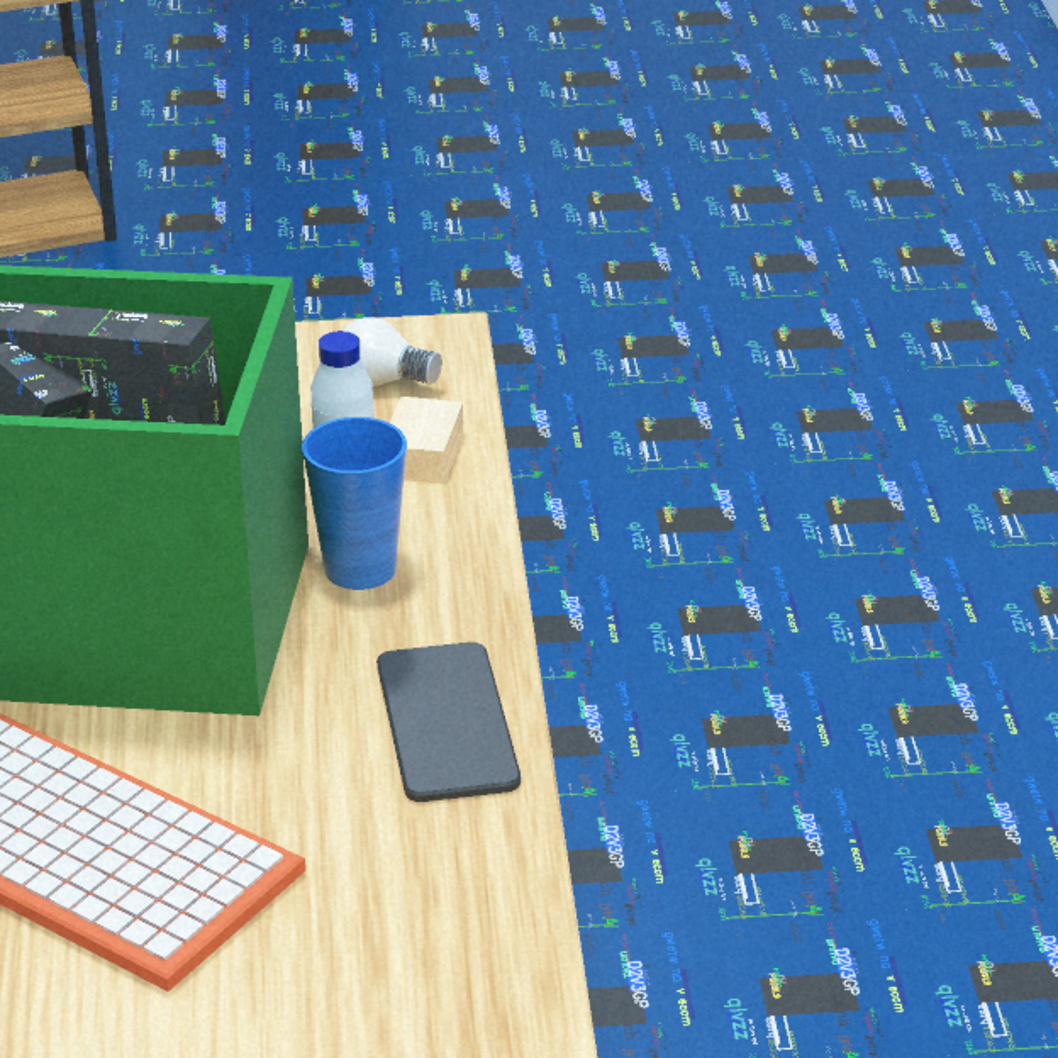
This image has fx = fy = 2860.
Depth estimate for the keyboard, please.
about 1.8 m
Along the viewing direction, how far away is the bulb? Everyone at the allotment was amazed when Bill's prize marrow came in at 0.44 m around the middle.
about 2.2 m
